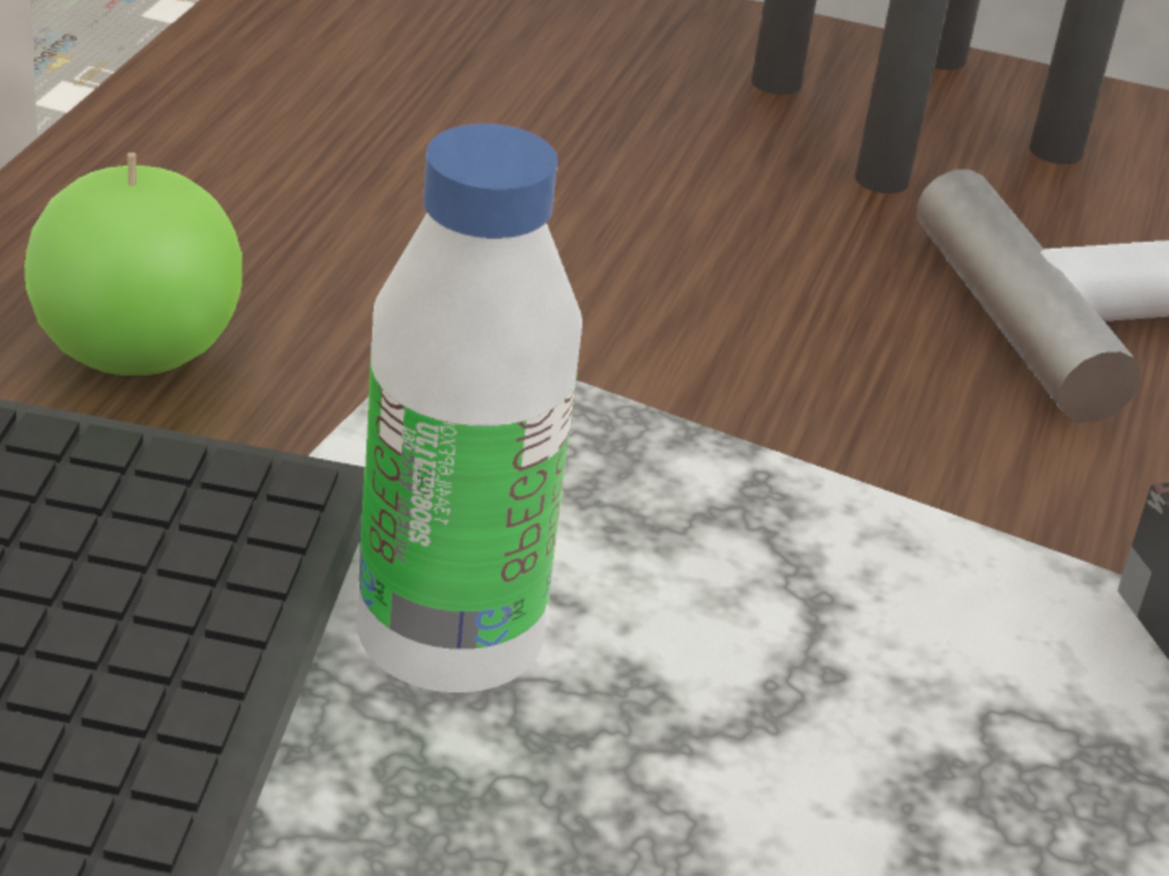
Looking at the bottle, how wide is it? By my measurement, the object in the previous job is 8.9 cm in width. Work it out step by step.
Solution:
Distance from the camera ~ 51.8 cm
Opposite edges: (370, 398), (569, 418)
Size in the image = sqrt((569 - 370)**2 + (418 - 398)**2) = 200 px
Focal length ~ 2150 px
Actual size = distance from the camera * size in the image / focal length = 51.8 * 200 / 2150 = 4.8 cm
